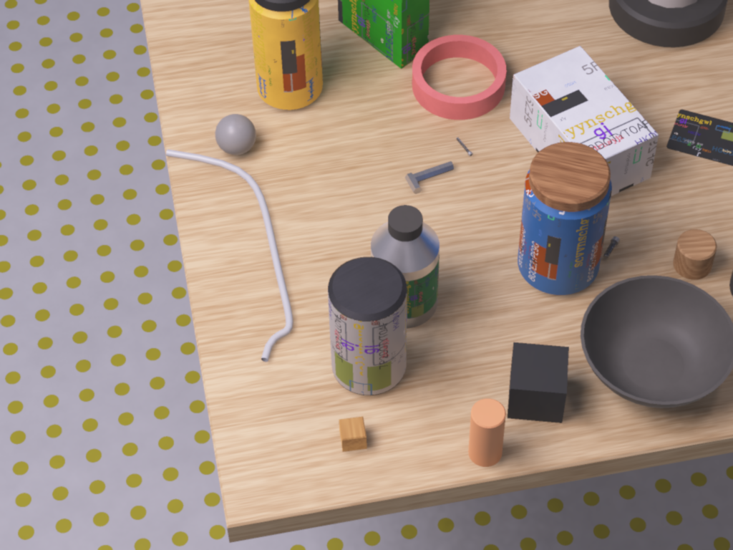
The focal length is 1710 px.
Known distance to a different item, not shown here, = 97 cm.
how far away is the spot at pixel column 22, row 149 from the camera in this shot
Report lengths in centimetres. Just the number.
248
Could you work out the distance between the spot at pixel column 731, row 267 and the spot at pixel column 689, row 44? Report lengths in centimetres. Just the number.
28
